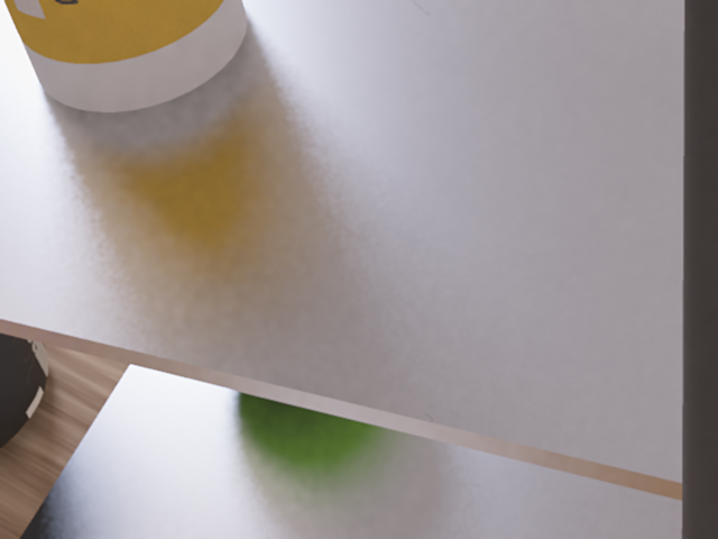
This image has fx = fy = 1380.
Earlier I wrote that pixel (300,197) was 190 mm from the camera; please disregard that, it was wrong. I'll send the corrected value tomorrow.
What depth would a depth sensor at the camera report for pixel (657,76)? approximately 312 mm
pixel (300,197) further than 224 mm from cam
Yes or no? yes
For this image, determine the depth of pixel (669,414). approximately 249 mm
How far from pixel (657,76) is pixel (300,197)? approximately 85 mm
